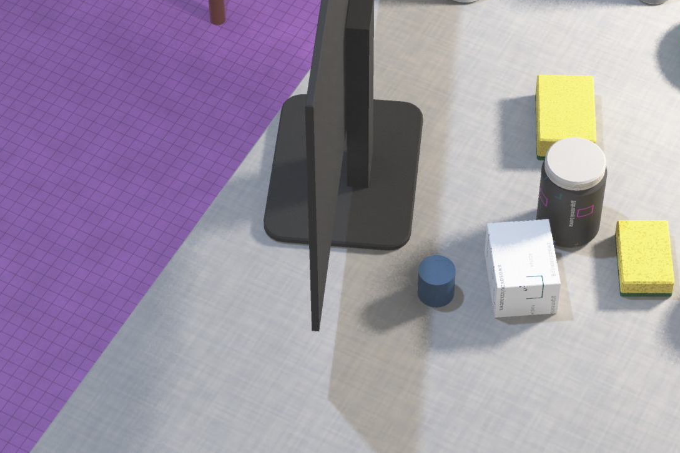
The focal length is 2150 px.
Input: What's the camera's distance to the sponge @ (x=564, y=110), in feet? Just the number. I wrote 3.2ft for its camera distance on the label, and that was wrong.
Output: 8.3
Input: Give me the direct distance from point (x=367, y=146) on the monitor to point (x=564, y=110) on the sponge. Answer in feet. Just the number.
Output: 0.8
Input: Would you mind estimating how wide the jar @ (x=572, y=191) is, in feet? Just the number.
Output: 0.2
